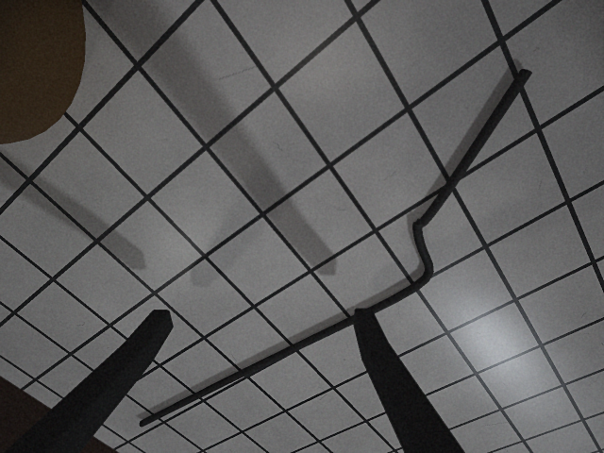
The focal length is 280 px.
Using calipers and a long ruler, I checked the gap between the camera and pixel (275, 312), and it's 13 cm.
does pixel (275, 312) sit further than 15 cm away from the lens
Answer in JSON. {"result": false}
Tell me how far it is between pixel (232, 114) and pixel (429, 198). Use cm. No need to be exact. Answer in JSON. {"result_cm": 8}
